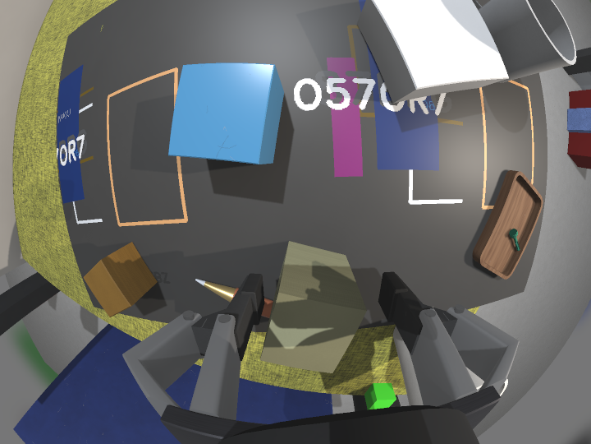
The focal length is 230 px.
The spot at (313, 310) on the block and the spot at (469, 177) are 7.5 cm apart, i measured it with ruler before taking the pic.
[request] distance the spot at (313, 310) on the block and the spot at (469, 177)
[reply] A straight line from the spot at (313, 310) on the block to the spot at (469, 177) would be 7.5 cm long.
